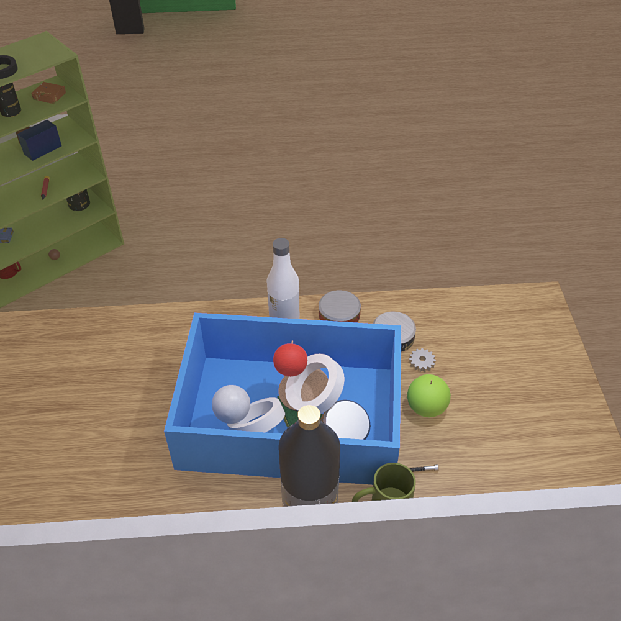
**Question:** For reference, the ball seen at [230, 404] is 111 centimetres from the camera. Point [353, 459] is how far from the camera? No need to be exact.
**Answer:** Depth: 107 centimetres.

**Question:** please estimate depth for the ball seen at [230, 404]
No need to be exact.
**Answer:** The camera is 111 centimetres from the ball seen at [230, 404].

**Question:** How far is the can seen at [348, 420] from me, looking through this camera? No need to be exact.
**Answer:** The camera is 113 centimetres from the can seen at [348, 420].

